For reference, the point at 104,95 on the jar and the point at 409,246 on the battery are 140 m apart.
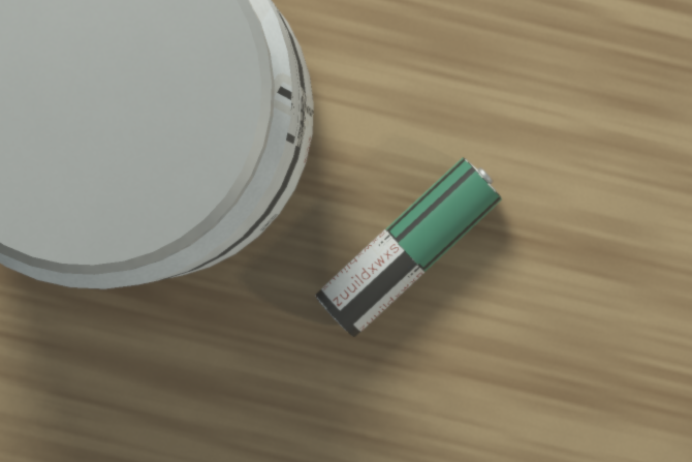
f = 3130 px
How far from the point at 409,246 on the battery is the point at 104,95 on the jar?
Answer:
It looks closer to 140 mm, so I'd double-check that 140 m.
